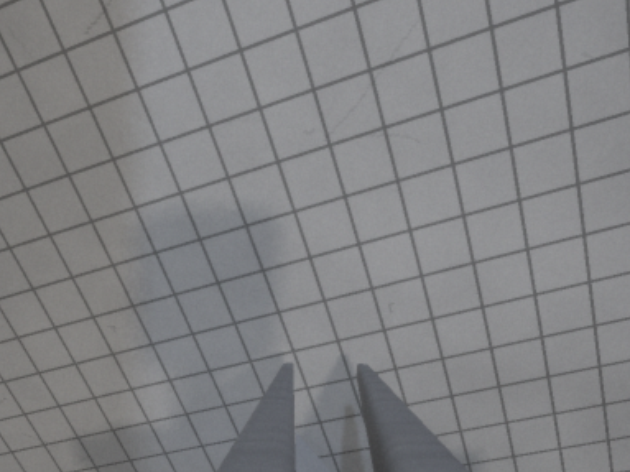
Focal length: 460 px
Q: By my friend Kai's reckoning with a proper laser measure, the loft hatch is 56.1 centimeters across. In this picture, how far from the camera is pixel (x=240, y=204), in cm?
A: 11.7
